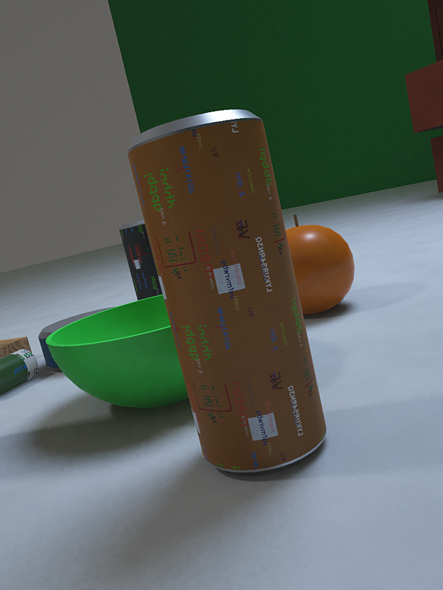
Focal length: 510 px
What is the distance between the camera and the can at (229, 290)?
Approximately 17.8 centimetres.
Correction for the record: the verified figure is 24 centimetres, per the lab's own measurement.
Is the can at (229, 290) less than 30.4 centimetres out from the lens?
Yes.
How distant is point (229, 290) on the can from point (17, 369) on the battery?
Approximately 38.4 centimetres.
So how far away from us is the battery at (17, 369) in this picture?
Approximately 54.3 centimetres.
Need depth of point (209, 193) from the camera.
Approximately 23.3 centimetres.
